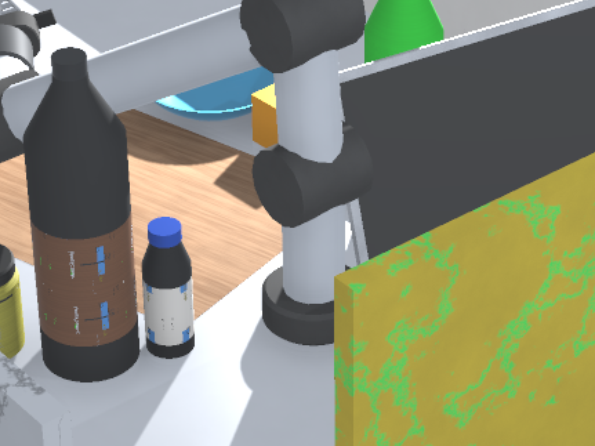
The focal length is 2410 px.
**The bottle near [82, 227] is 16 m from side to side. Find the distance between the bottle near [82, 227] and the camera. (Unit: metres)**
2.06 m

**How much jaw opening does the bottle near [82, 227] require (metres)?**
It looks closer to 0.09 m, so I'd double-check that 16 m.

